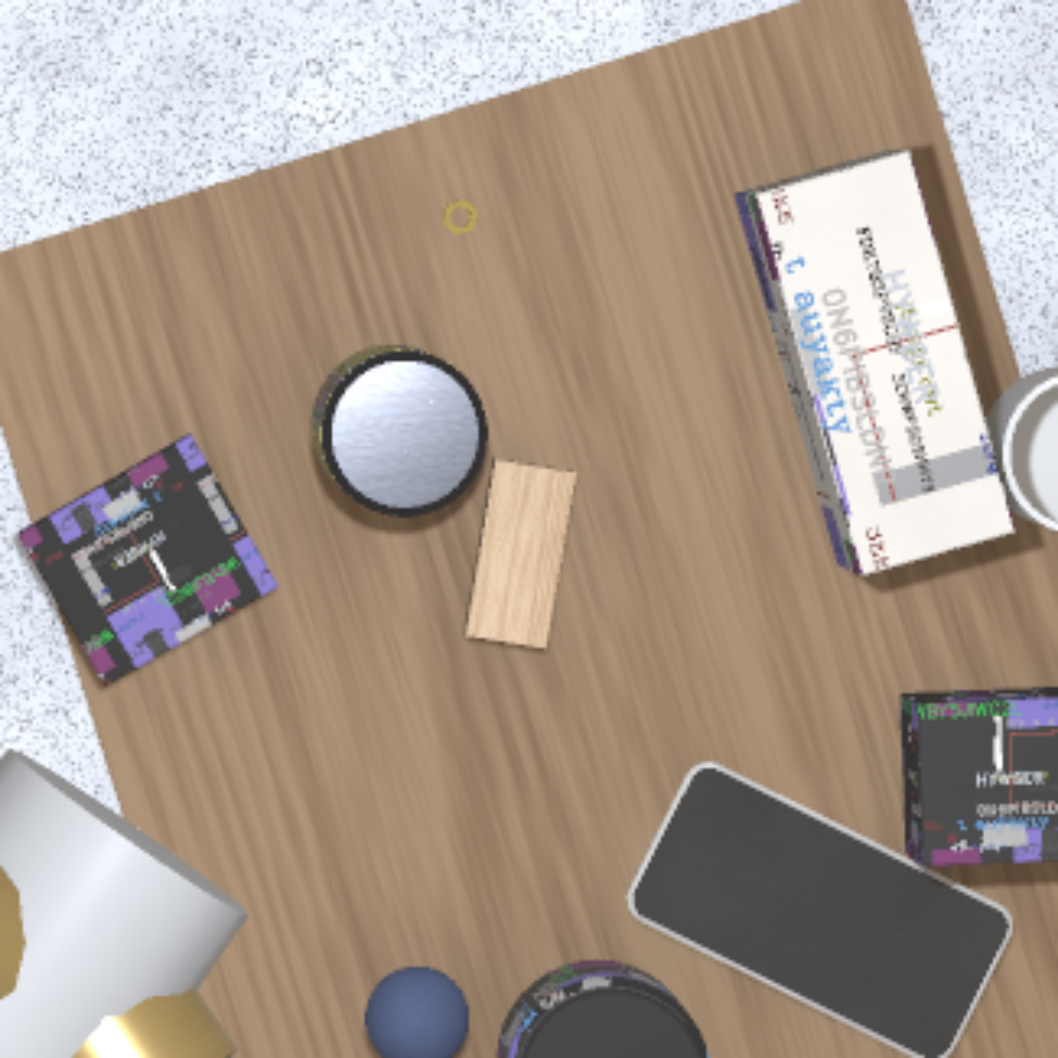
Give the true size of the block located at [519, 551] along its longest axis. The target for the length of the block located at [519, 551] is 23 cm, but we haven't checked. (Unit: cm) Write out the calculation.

Distance ≈ 366.9 cm
Opposite edges: (505, 638), (533, 468)
Apparent size = √((533 - 505)² + (638 - 468)²) = 172 px
Focal length ≈ 9020 px
Real size = distance · apparent size / focal length = 366.9 · 172 / 9020 = 7.0 cm
